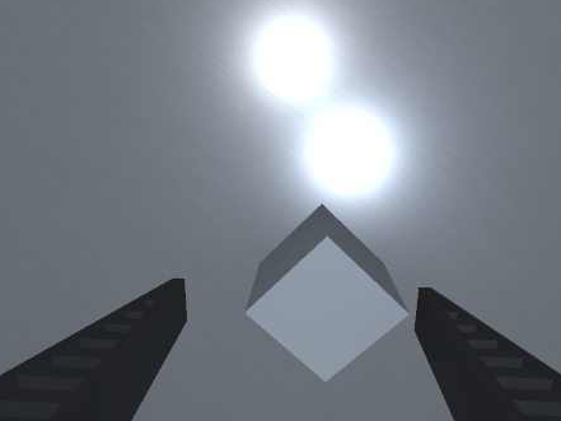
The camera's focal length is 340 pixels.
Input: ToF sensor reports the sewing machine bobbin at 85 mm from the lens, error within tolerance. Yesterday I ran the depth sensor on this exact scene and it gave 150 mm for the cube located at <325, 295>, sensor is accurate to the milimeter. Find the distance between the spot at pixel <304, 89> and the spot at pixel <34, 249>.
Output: 184 mm
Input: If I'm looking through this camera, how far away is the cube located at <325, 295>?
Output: 150 mm
